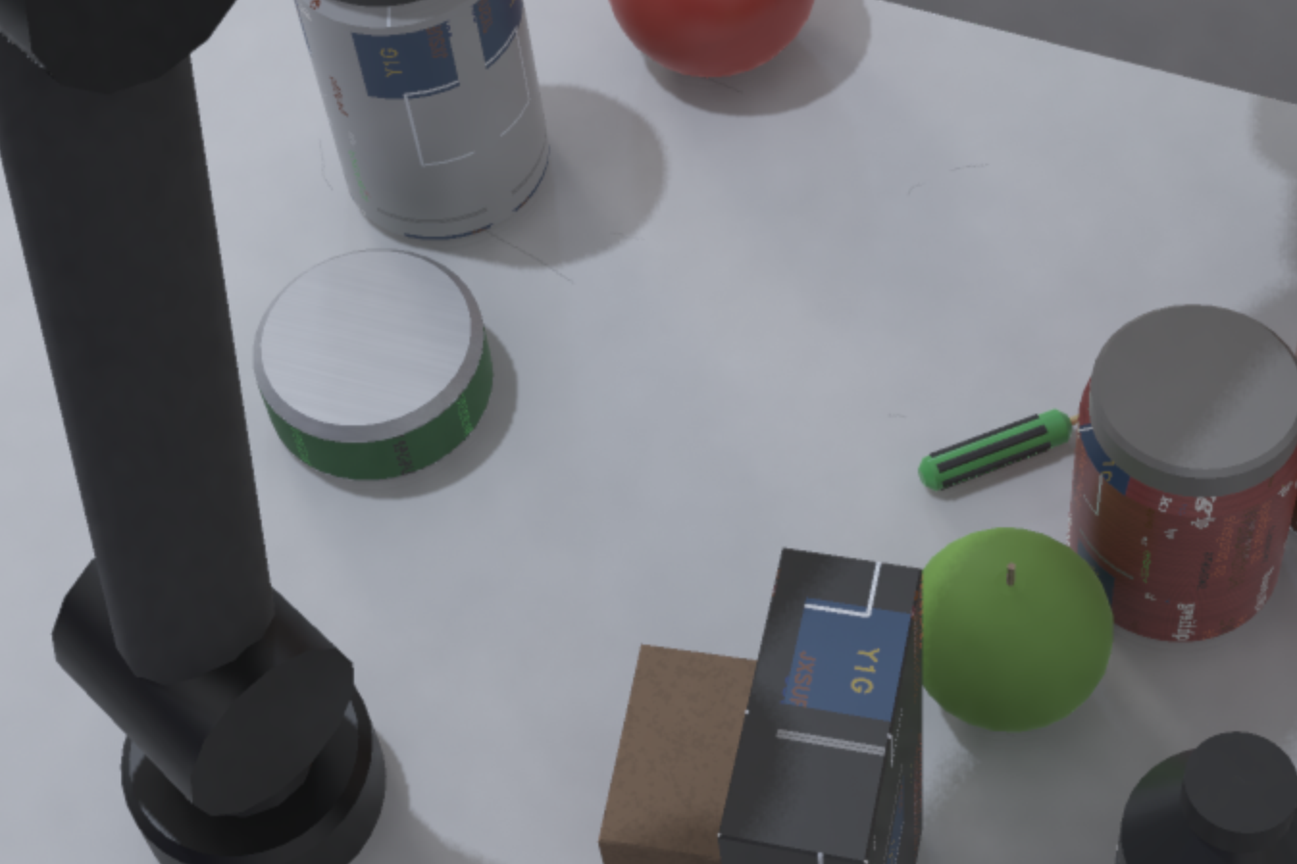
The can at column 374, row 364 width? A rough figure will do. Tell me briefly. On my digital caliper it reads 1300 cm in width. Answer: Roughly 8 cm. The 1300 cm figure must have the wrong number or unit.
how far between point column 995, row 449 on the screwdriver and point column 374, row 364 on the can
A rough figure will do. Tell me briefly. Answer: The distance is about 22 cm.
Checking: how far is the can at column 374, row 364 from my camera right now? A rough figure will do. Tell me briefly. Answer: It's about 94 cm away.
